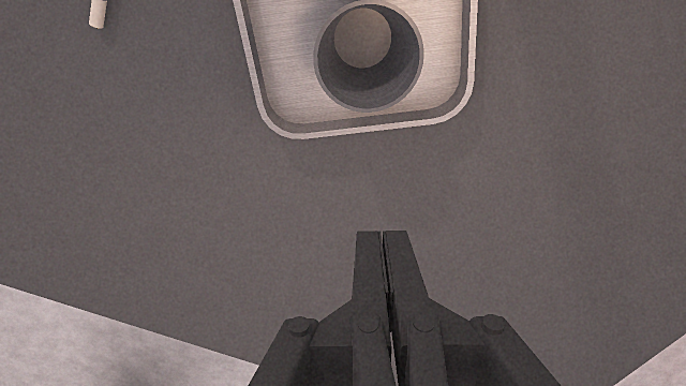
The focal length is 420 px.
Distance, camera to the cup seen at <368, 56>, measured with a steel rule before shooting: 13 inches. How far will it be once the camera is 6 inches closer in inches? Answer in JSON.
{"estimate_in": 7}
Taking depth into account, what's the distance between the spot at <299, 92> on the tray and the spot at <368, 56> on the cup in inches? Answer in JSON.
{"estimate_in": 2.5}
